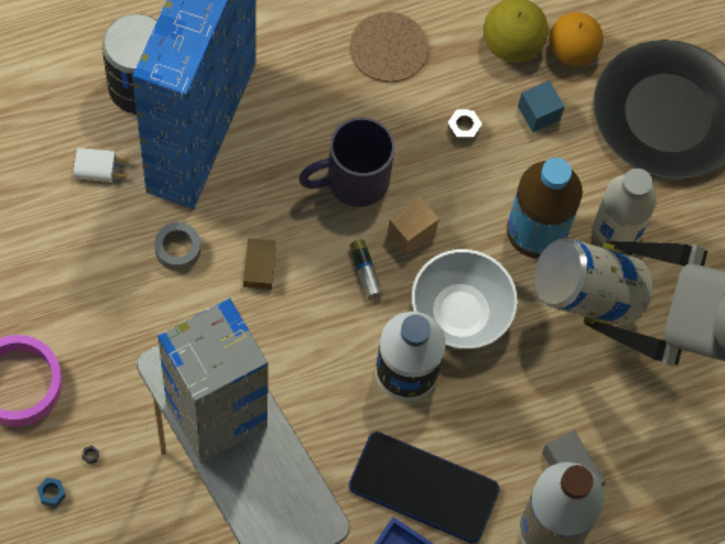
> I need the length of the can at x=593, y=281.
roughly 12 cm
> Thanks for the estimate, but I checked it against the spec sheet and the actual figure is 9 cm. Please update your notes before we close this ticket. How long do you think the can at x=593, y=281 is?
9 cm
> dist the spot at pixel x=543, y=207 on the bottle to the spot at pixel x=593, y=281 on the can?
roughly 7 cm
